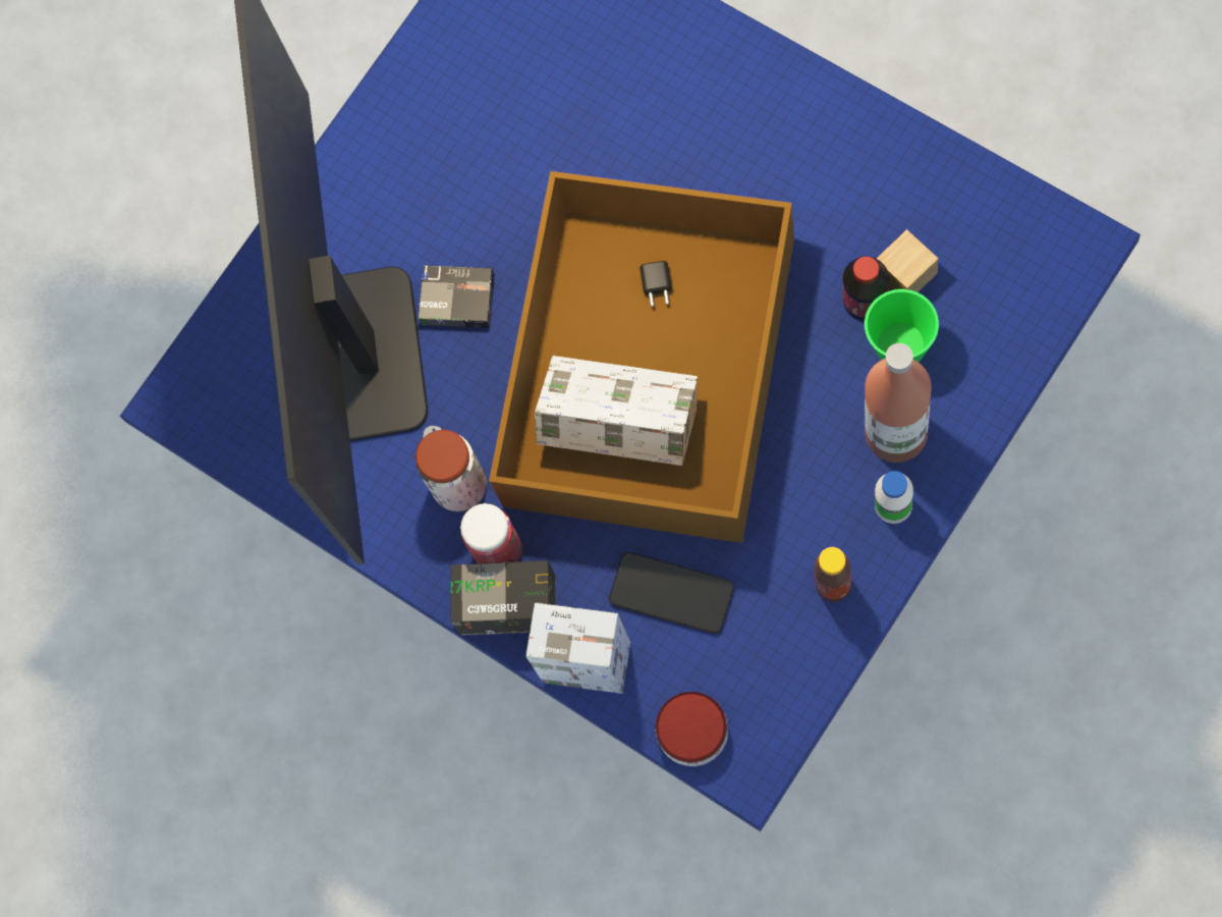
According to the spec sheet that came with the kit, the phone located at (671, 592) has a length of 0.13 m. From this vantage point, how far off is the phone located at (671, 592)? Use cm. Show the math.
Actual span ≈ 13.0 cm (from the question)
Opposite edges: (615, 577), (727, 608)
Apparent span = √((727 - 615)² + (608 - 577)²) = 116 px
Focal length ≈ 2500 px
Depth = focal length · actual span / apparent span = 2500 · 13.0 / 116 = 280.2 cm
